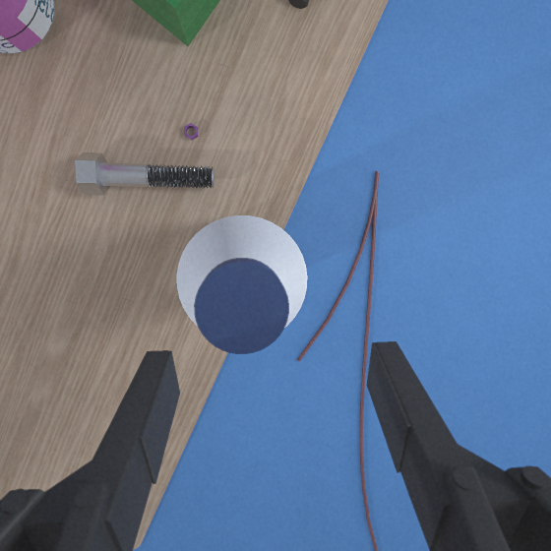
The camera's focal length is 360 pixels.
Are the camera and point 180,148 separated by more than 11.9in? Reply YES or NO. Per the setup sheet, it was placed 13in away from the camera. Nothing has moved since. YES
